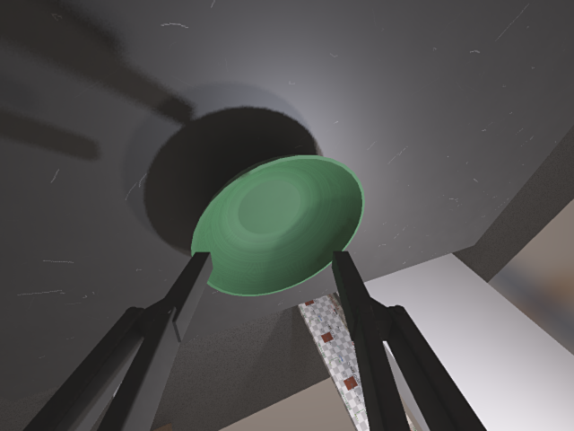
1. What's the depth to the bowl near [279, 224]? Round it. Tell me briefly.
30 cm.
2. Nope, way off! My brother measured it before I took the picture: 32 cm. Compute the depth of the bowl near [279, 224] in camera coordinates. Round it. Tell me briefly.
Depth: 32 cm.
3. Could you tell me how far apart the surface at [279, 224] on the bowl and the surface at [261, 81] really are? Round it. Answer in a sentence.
I get 17 cm.
